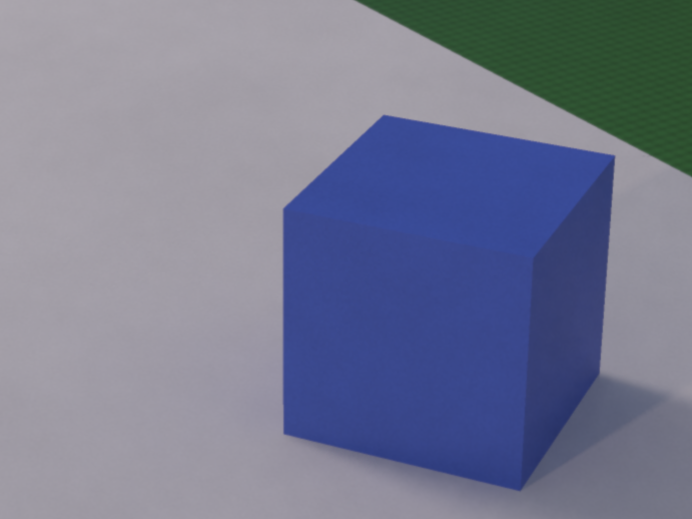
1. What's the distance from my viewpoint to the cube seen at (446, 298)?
371 mm.
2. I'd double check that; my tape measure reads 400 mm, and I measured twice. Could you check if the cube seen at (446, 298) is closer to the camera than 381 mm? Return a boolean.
False
